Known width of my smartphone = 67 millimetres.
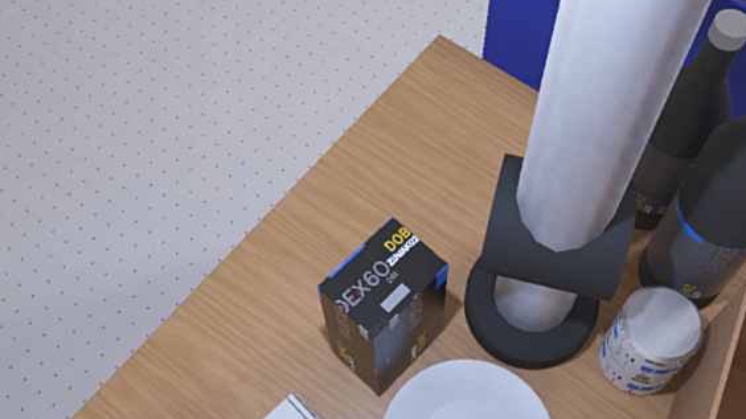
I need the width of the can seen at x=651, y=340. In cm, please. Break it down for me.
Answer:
Distance from the camera ~ 74.8 cm
Edge pixels: (619, 314), (680, 367)
Apparent size = sqrt((680 - 619)**2 + (367 - 314)**2) = 81 px
Focal length ~ 840 px
Actual size = distance from the camera * apparent size / focal length = 74.8 * 81 / 840 = 7.2 cm
